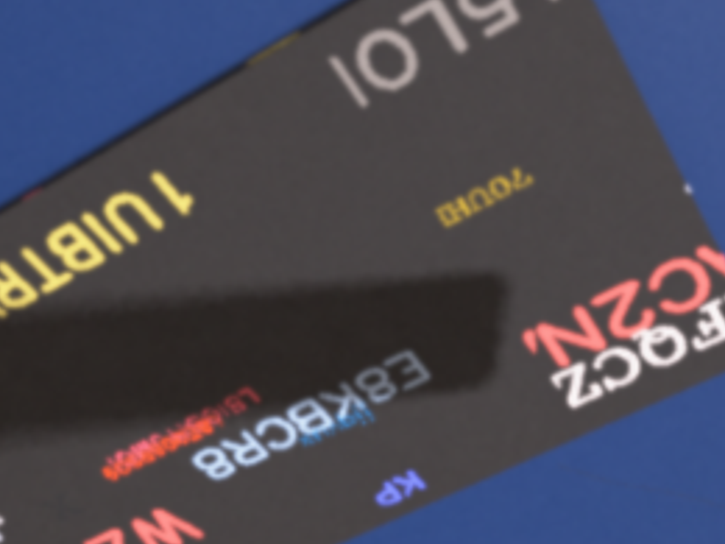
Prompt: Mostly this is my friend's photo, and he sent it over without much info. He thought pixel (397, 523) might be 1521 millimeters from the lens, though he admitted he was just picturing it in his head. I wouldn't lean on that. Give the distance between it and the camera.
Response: About 133 millimeters.

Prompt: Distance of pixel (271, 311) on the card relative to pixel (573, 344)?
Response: roughly 29 millimeters

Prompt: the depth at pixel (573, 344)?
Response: I'd estimate 118 millimeters.

